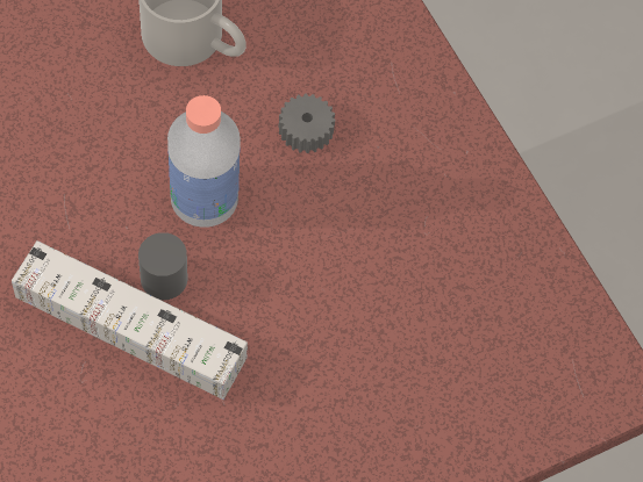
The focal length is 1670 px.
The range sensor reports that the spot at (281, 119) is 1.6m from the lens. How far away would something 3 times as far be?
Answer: 4.8m
